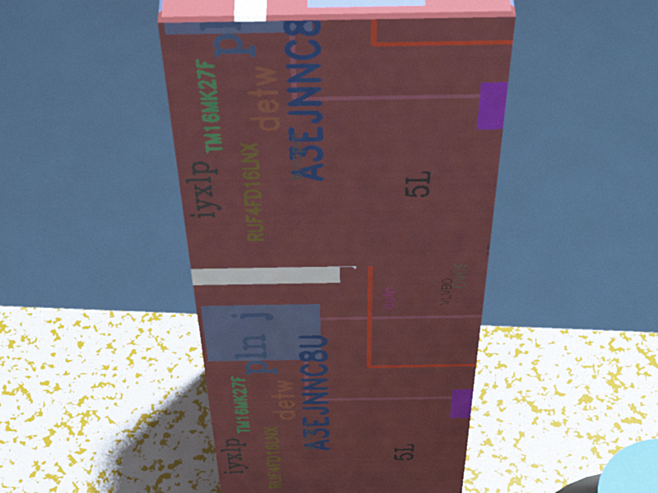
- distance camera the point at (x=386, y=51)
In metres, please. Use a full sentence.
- Measured from the camera, the point at (x=386, y=51) is 0.286 meters away.
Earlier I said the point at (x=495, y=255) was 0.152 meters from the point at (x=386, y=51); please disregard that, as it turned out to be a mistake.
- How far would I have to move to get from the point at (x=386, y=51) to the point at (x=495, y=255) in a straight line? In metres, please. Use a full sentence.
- The distance from the point at (x=386, y=51) to the point at (x=495, y=255) is 1.462 meters.
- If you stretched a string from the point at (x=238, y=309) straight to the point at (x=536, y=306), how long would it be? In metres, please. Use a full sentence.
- From the point at (x=238, y=309) to the point at (x=536, y=306) it is 1.362 meters.
